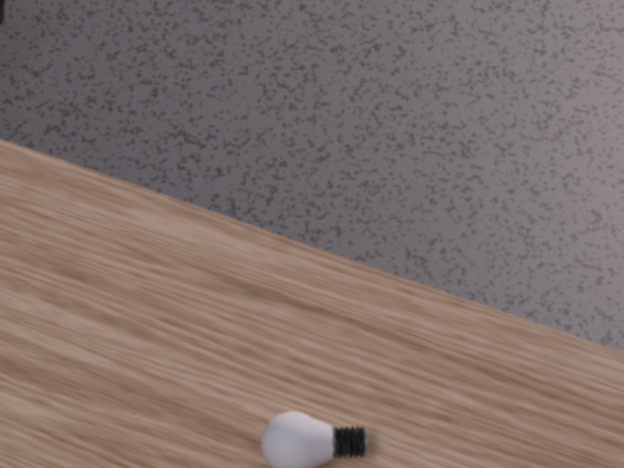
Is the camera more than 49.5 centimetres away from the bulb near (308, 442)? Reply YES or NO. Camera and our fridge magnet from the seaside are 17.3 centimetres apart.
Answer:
YES
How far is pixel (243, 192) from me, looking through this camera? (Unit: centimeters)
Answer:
155.8 centimetres
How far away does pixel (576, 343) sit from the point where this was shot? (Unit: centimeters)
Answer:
65 centimetres
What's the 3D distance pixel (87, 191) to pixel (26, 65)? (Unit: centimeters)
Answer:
98.6 centimetres
